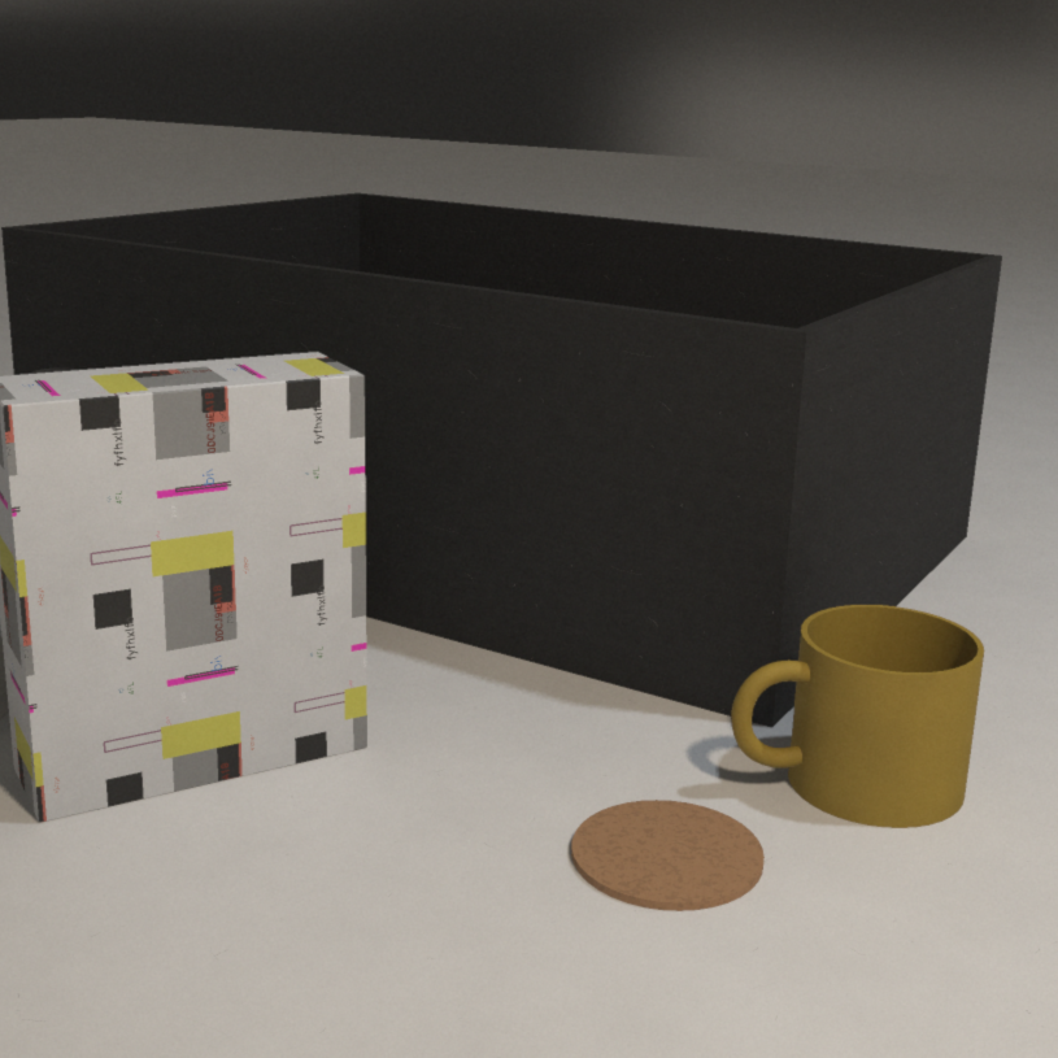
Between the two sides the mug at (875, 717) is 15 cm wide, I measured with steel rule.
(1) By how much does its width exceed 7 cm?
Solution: It works out to 8 cm.
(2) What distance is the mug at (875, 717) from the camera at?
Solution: The depth is 87.7 cm.
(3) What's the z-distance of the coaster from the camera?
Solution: The depth is 84.7 cm.
